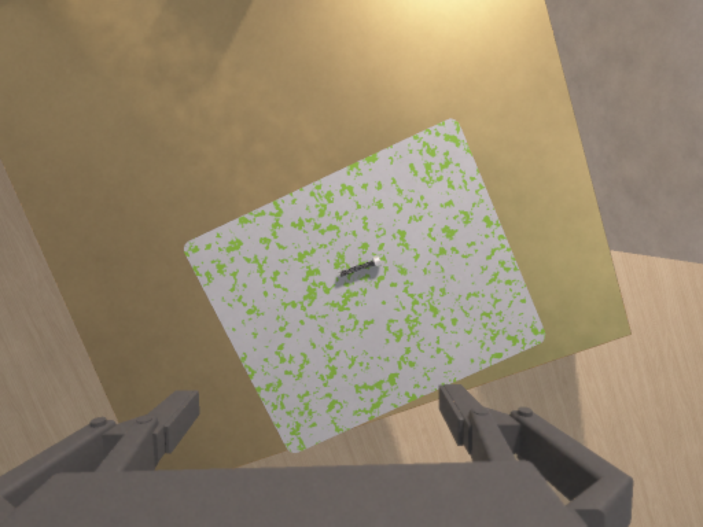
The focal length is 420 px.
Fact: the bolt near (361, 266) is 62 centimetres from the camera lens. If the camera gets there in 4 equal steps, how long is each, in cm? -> 15.5
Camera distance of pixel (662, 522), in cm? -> 161.8
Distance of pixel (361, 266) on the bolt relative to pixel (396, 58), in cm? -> 30.4
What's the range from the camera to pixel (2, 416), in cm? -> 149
